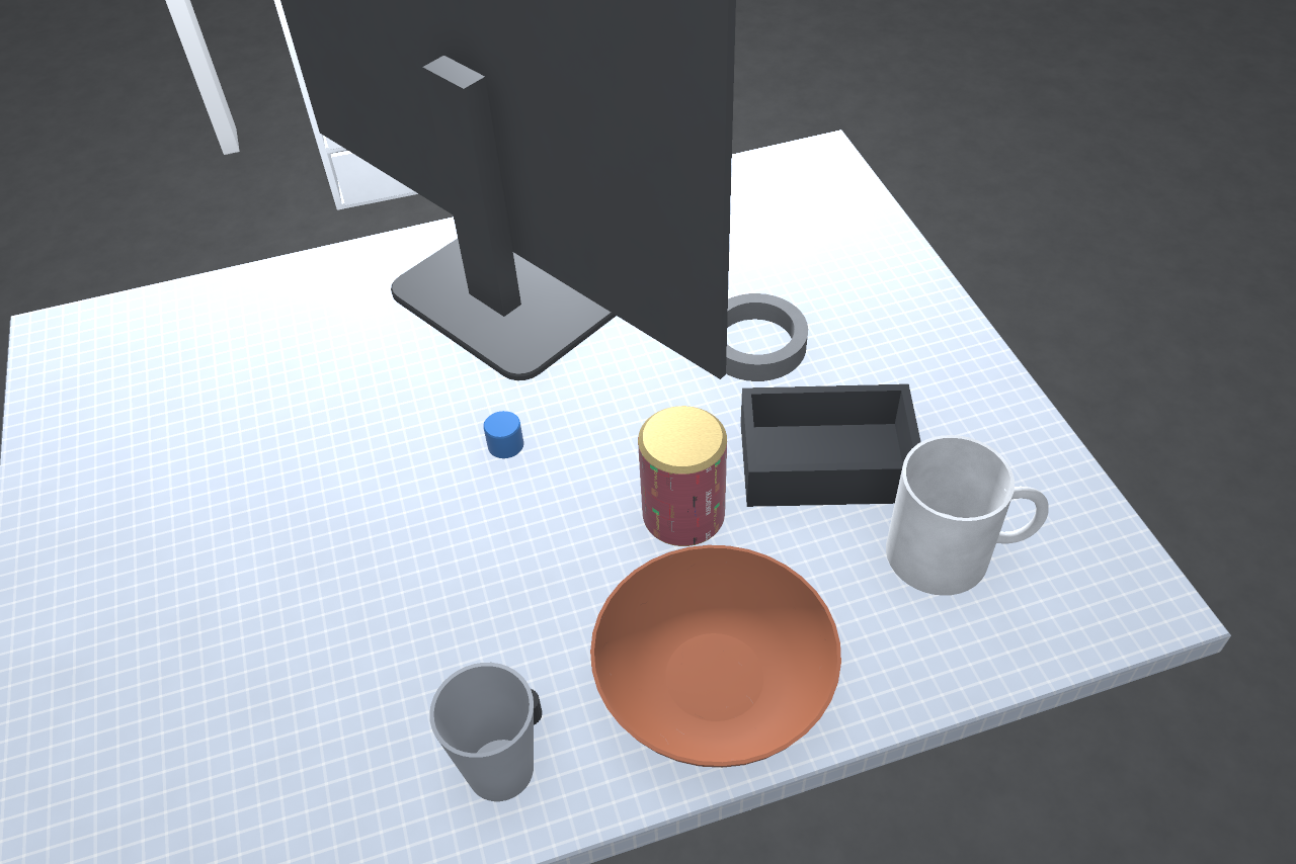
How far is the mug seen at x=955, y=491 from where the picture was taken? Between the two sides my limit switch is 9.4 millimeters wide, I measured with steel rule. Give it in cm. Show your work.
True size ≈ 13.1 cm
Opposite edges: (894, 570), (1005, 459)
Apparent size = sqrt((1005 - 894)^2 + (570 - 459)^2) = 157 px
Focal length ≈ 1130 px
Distance from the camera = focal length * true size / apparent size = 1130 * 13.1 / 157 = 94.3 cm
